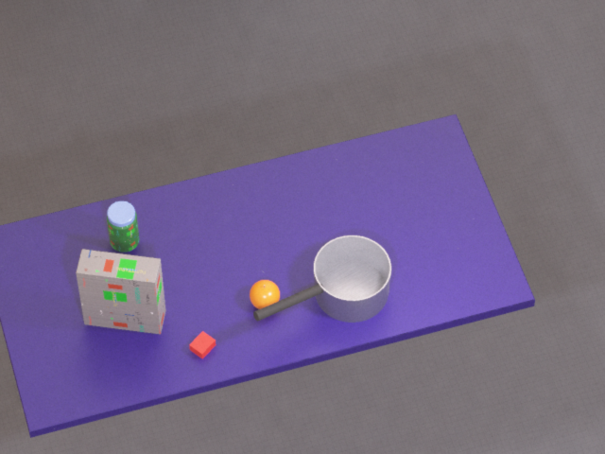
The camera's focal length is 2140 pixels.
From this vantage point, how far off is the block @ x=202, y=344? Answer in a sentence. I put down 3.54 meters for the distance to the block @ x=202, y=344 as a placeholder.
The depth is 4.65 meters.
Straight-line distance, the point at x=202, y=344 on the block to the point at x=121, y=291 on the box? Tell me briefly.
About 0.22 meters, straight-line.
